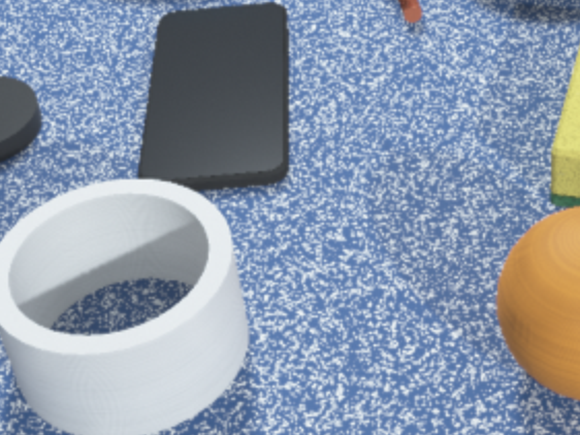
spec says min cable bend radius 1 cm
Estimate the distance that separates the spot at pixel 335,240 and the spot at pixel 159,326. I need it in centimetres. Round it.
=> 12 cm
